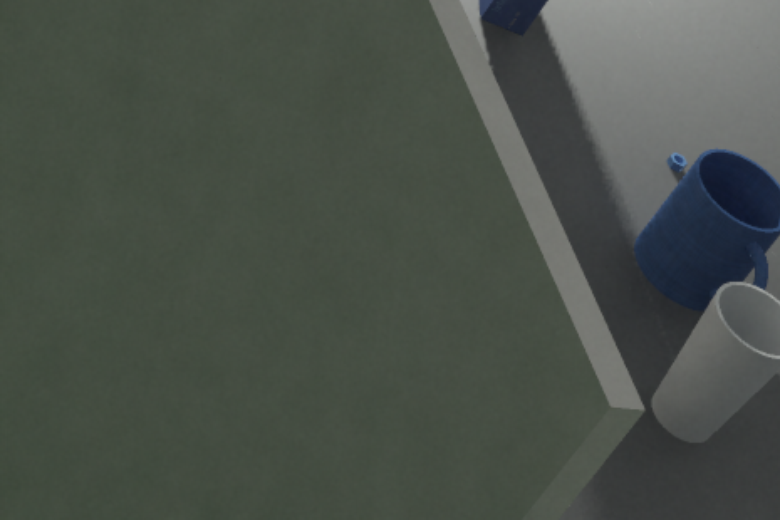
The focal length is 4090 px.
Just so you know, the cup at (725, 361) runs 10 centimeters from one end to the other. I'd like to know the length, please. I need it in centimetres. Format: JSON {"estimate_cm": 10}
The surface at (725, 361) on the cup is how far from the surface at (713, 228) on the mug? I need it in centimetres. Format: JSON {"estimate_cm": 13}
